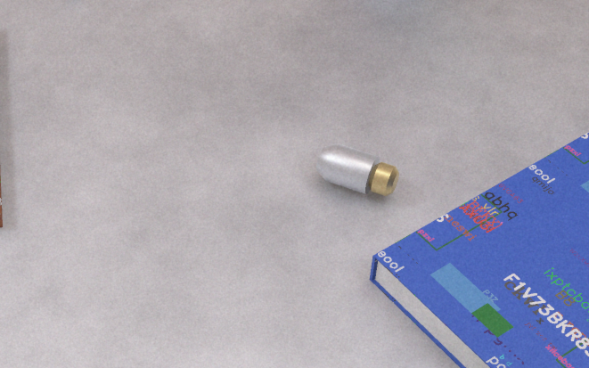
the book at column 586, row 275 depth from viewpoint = 72.2 cm
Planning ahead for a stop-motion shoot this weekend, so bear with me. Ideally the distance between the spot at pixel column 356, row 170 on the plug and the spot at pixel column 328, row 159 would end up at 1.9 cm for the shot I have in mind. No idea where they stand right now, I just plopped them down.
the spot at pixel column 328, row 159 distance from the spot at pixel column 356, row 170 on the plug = 1.8 cm
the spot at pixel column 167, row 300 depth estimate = 72.3 cm
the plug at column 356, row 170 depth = 77.1 cm
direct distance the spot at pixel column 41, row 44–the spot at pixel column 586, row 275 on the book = 37.7 cm
